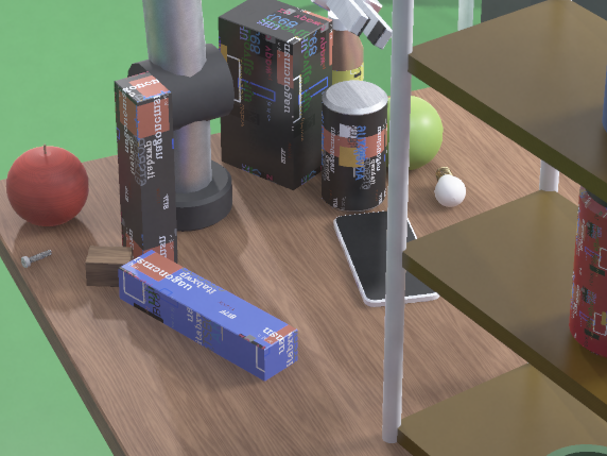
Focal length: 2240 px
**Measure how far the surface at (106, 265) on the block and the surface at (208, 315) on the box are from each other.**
approx. 0.14 m

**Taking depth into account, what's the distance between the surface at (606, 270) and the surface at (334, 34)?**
approx. 0.73 m

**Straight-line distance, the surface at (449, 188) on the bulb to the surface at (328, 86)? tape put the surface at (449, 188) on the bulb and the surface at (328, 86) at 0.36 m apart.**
0.36 m

